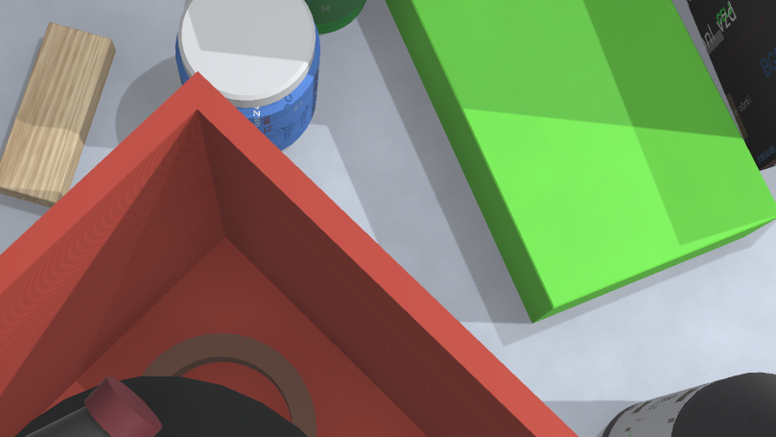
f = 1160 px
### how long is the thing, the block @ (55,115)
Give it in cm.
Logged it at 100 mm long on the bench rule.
10cm.

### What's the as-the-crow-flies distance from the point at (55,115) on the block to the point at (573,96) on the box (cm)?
Approx. 27.7cm.

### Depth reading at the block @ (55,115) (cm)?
Approx. 63.7cm.

